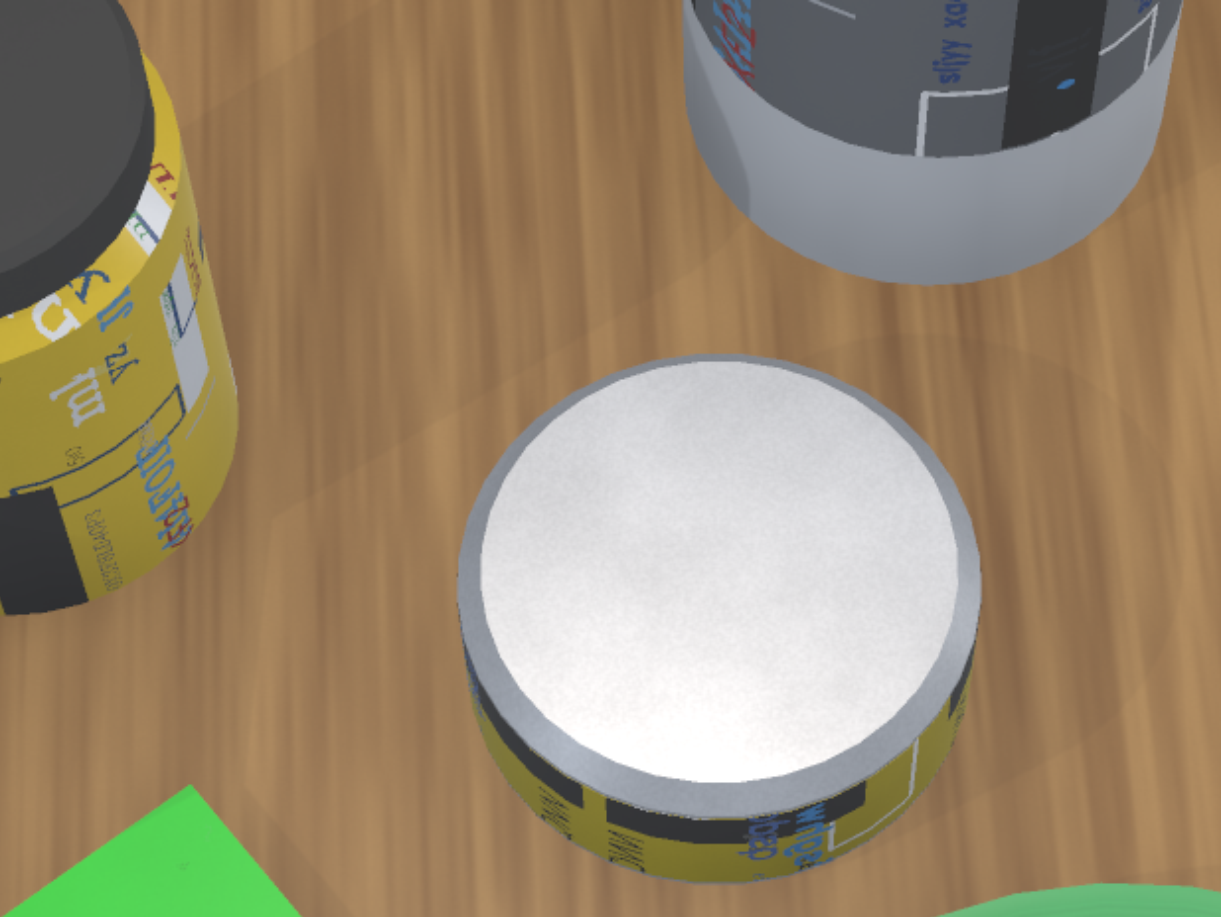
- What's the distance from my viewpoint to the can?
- 60.7 cm
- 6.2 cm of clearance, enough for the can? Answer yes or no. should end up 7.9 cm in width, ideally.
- no
